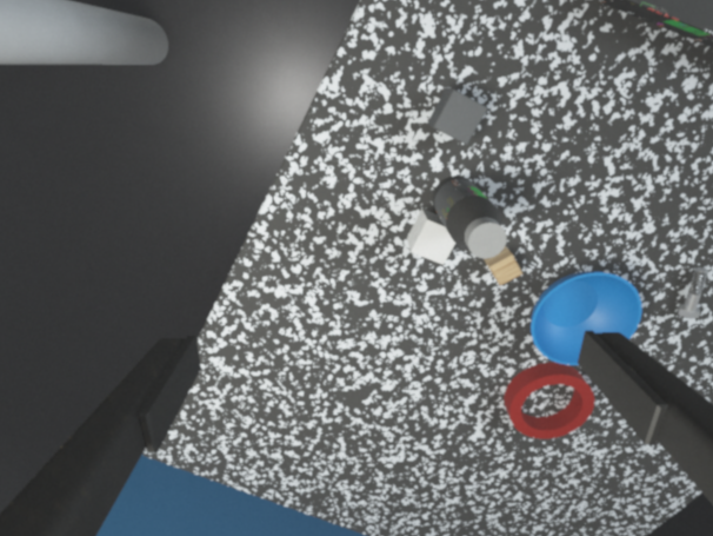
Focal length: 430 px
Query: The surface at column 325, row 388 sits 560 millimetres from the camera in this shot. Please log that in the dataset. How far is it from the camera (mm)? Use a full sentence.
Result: In camera coordinates, the surface at column 325, row 388 has a depth of 560 millimetres.
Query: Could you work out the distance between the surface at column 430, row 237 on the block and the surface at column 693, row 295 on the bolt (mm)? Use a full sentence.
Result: As the crow flies, the surface at column 430, row 237 on the block to the surface at column 693, row 295 on the bolt is 319 millimetres.
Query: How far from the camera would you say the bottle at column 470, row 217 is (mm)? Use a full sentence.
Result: The camera sees the bottle at column 470, row 217 at a depth of 354 millimetres.
